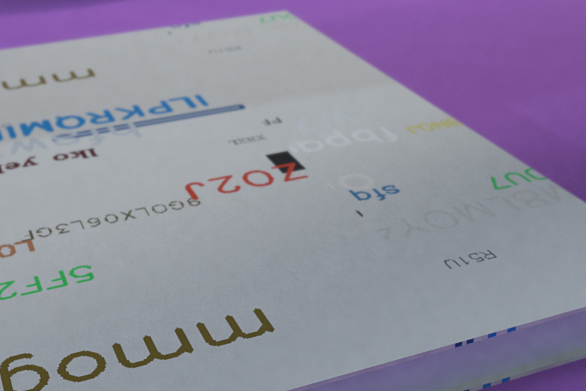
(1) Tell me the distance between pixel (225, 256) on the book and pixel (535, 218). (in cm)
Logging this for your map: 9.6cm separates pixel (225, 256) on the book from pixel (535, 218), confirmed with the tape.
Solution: 9.6cm
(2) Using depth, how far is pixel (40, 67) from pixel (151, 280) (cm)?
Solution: 19.8cm
